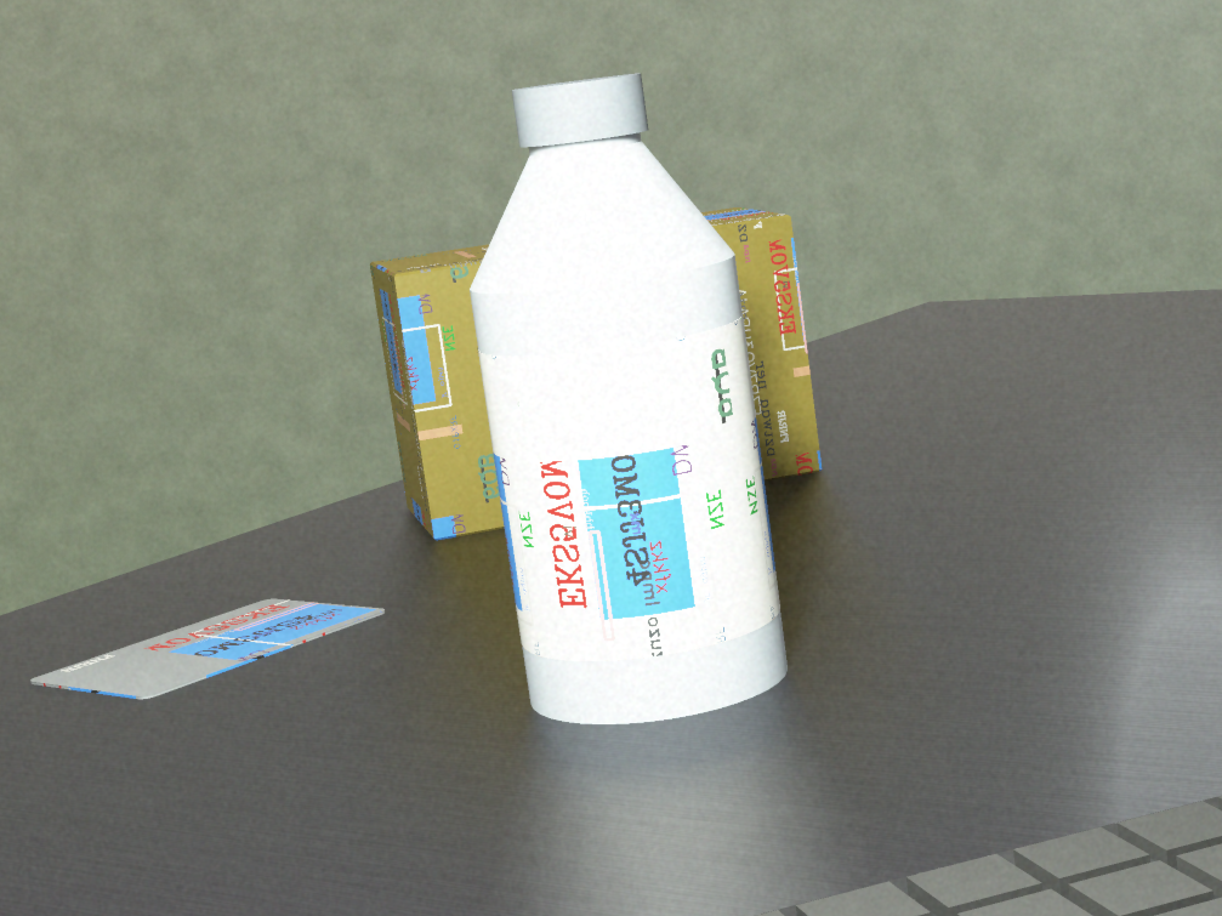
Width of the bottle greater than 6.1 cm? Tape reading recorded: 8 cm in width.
yes
